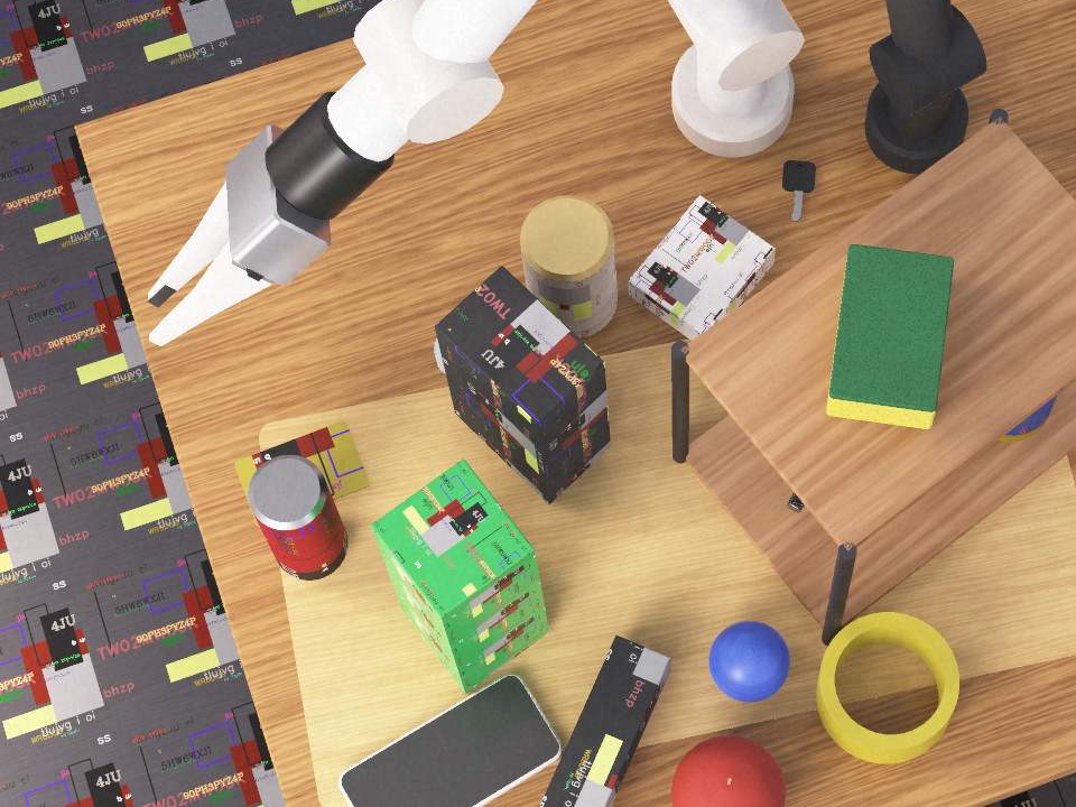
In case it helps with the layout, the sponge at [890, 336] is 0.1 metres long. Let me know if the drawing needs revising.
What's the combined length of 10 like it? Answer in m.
It works out to 1 metre.
